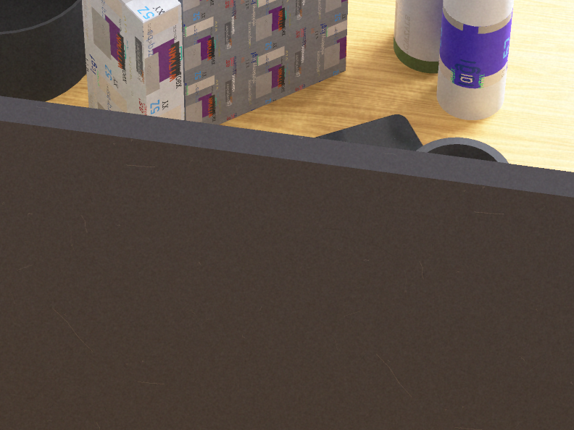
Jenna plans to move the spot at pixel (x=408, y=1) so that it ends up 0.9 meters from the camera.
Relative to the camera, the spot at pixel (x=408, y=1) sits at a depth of 2.3 meters.
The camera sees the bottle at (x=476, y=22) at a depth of 2.3 meters.
